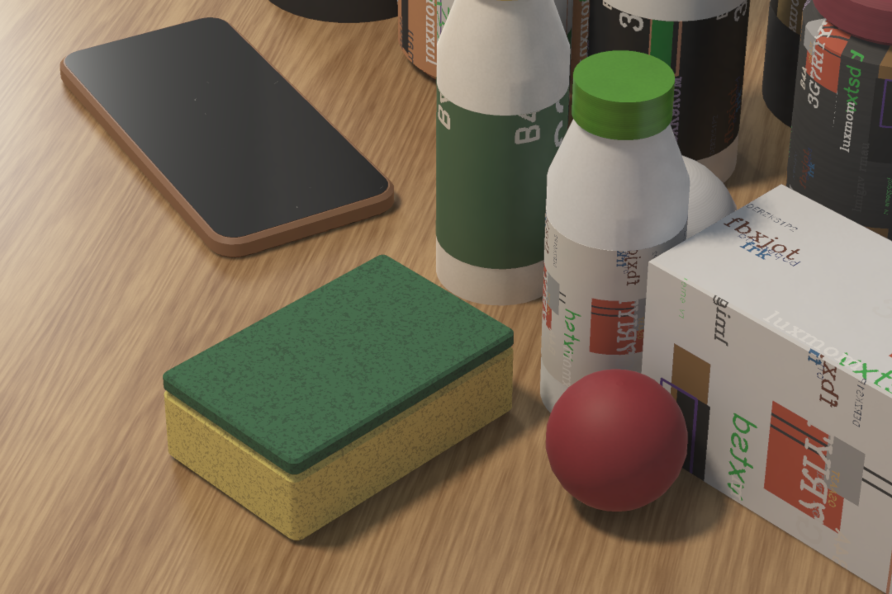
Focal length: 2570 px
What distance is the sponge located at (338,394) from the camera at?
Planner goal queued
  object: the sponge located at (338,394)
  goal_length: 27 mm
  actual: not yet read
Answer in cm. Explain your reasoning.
True size ≈ 10.0 cm
Edges: (201, 475), (473, 306)
Apparent size = √((473 - 201)² + (475 - 306)²) = 320 px
Distance = focal length × true size / apparent size = 2570 × 10.0 / 320 = 80.3 cm
